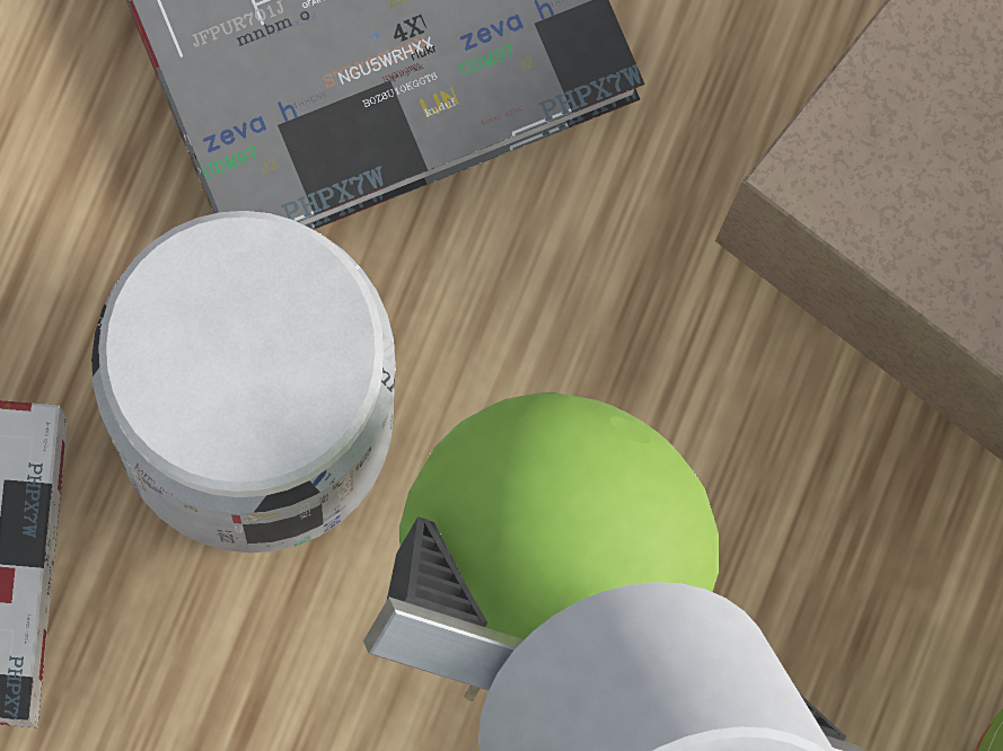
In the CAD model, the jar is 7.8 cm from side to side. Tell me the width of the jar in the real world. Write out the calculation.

Real size ~ 7.8 cm (from the question)
There's nothing to calculate: the width is 7.8 cm.
